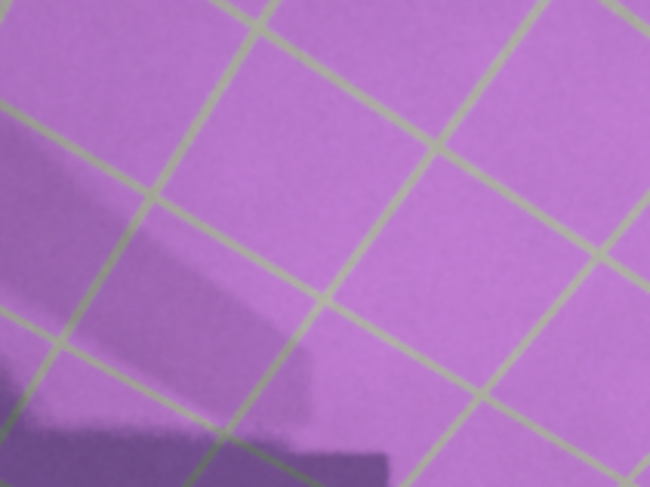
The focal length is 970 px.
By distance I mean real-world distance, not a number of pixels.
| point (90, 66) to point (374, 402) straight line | 53mm |
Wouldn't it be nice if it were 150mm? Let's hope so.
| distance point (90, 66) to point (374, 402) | 53mm |
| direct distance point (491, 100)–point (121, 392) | 59mm |
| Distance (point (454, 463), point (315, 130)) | 48mm |
